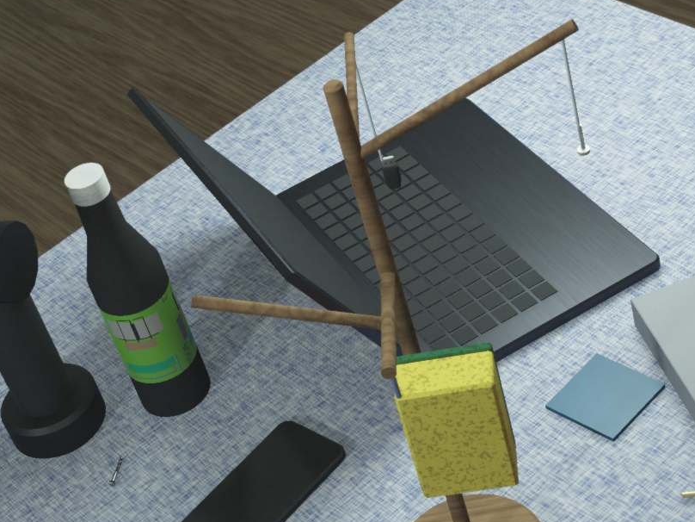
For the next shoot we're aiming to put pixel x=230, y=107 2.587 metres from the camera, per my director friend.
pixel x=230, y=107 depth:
3.121 metres
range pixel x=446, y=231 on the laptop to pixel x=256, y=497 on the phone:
0.308 metres
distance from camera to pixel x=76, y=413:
1.353 metres
